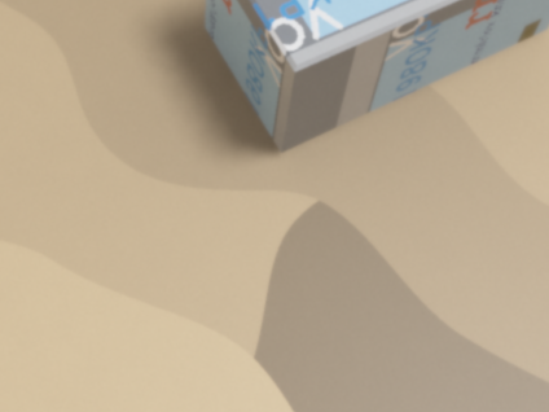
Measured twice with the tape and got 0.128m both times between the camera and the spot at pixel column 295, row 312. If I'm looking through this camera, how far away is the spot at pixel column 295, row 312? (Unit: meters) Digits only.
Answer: 0.128
